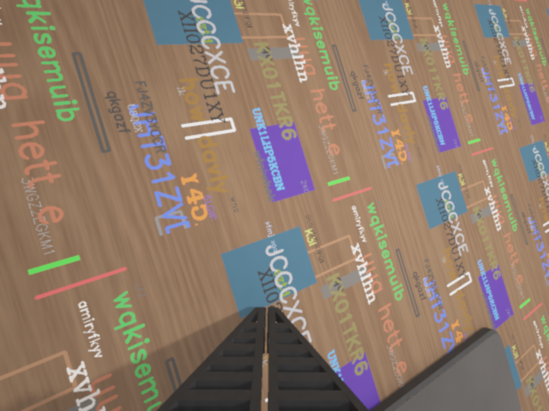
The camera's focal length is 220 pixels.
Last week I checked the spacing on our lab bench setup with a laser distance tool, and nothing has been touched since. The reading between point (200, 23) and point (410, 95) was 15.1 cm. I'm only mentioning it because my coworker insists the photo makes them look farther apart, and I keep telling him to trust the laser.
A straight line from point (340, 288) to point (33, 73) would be 17.8 cm long.
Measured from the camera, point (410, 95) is 16.9 cm away.
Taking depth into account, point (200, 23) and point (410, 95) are 15.1 cm apart.
